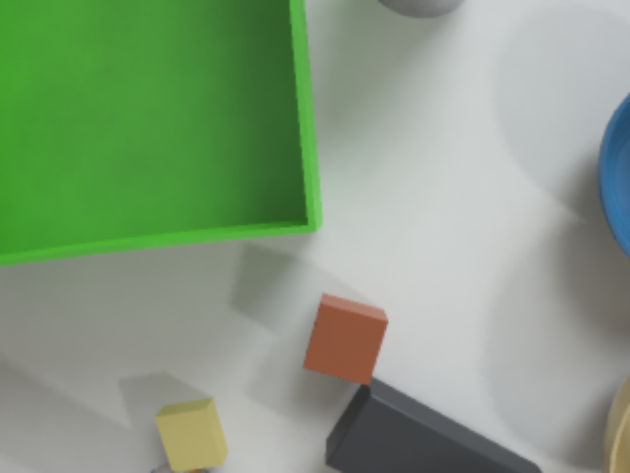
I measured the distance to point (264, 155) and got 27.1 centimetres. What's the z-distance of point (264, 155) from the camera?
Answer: 27.1 centimetres.
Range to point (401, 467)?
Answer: About 24.8 centimetres.
